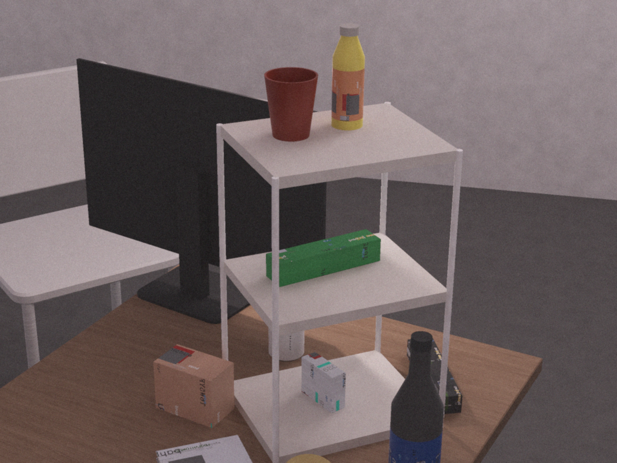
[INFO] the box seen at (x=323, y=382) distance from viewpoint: 6.3ft
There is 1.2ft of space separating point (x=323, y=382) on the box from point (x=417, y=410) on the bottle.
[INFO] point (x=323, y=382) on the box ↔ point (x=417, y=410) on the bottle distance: 1.2ft
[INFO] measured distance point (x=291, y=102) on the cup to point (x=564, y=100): 9.8ft
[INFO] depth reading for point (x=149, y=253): 10.3ft
